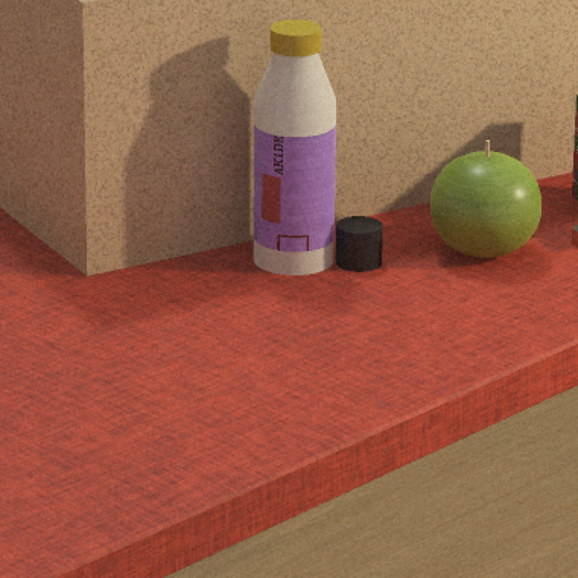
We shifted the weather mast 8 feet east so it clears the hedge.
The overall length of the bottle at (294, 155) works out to 0.5 feet.
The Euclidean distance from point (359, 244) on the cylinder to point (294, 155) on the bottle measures 0.2 feet.
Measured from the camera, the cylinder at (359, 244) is 5.4 feet away.
